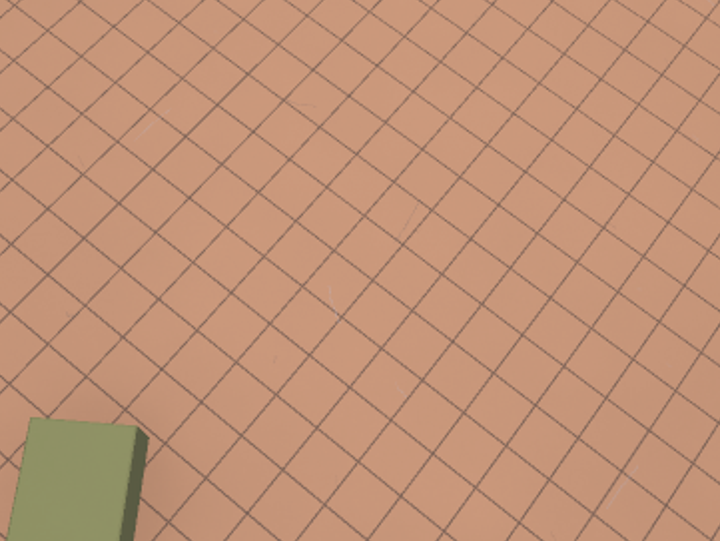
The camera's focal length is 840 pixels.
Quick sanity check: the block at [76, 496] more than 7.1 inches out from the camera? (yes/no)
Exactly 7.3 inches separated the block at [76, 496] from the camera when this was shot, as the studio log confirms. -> yes
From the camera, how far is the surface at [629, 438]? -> 8.6 inches
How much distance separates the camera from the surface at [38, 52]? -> 9.6 inches
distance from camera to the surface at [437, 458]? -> 8.4 inches
